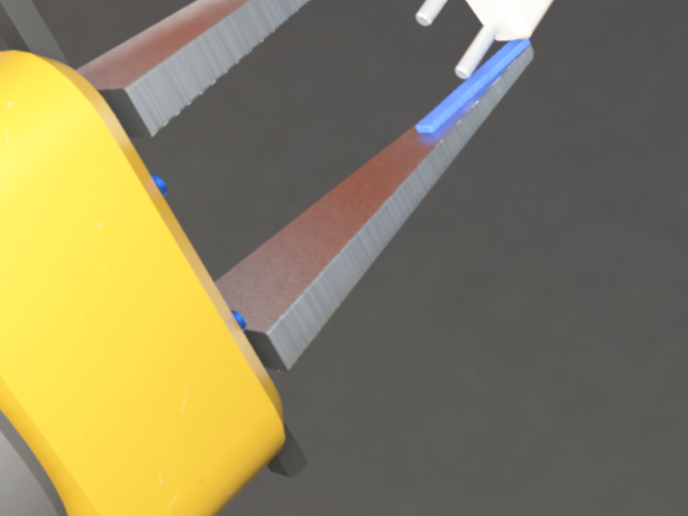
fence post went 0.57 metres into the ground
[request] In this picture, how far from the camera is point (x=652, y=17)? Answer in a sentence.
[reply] It's roughly 1.87 metres from the lens.
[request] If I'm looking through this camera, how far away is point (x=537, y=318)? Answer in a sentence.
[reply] I'd say 1.56 metres.
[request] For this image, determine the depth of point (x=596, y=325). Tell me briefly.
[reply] 1.54 metres, roughly.
